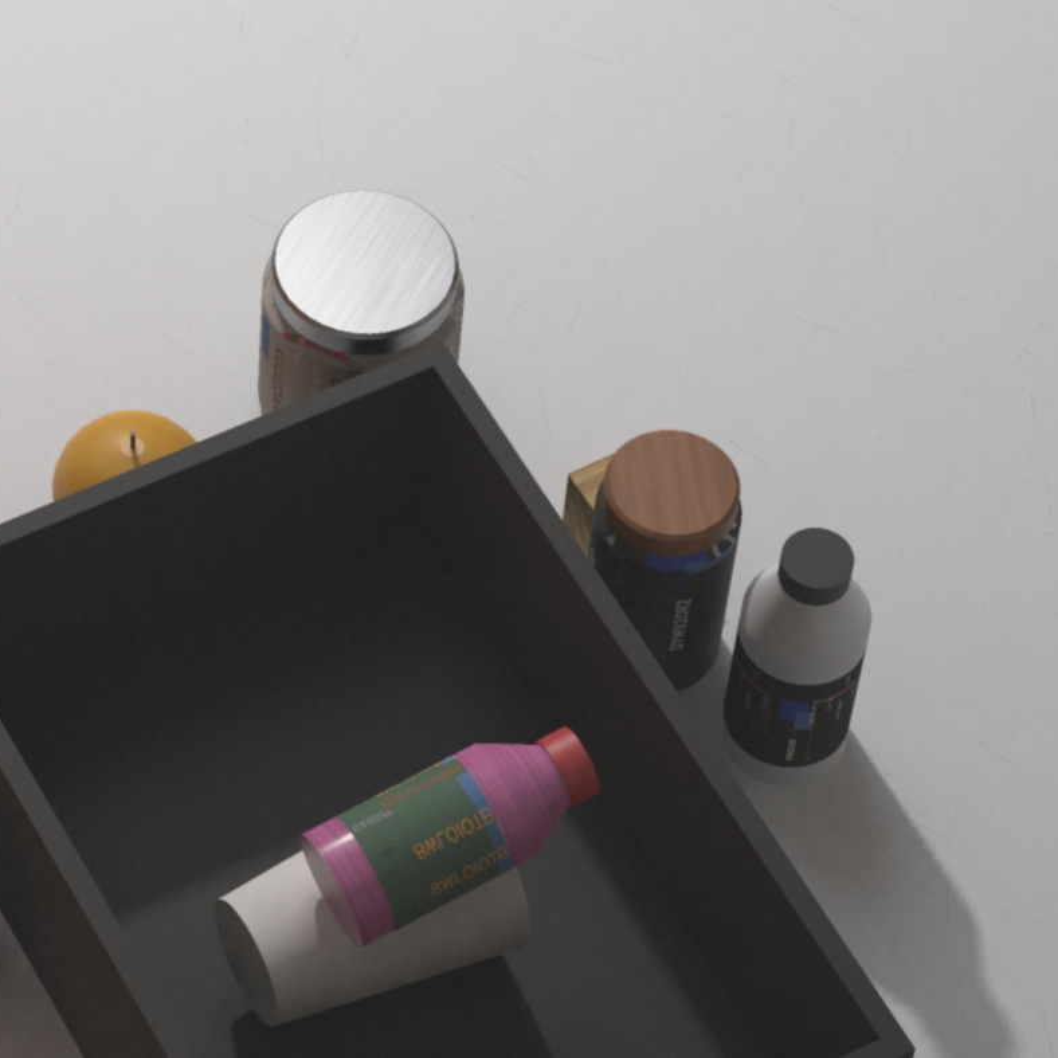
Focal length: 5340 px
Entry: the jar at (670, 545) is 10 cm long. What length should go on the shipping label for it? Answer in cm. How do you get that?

True size = 10.0 cm (your figure)
There's nothing to calculate: the length is 10.0 cm.
